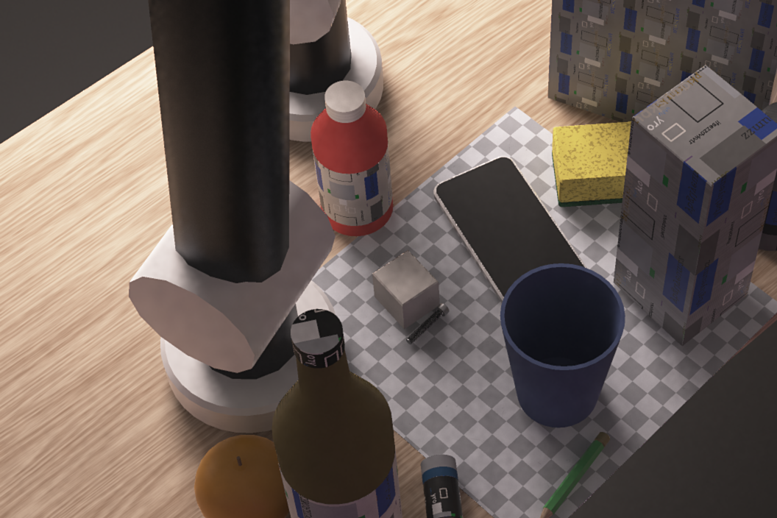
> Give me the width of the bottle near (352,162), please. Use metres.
0.057 m
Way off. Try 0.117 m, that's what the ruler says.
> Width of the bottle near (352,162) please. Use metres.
0.117 m
